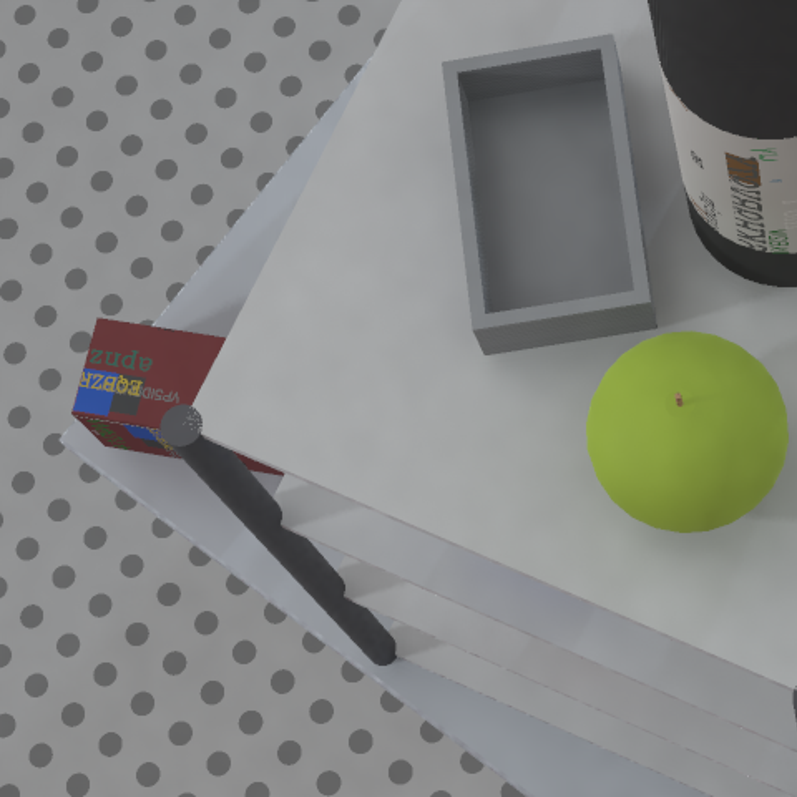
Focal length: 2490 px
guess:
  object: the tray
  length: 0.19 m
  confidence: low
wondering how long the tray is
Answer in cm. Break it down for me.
Depth ≈ 106.8 cm
Edge pixels: (525, 49), (566, 342)
Size in pixels = sqrt((566 - 525)^2 + (342 - 49)^2) = 296 px
Actual size = depth * size in pixels / focal length = 106.8 * 296 / 2490 = 12.7 cm
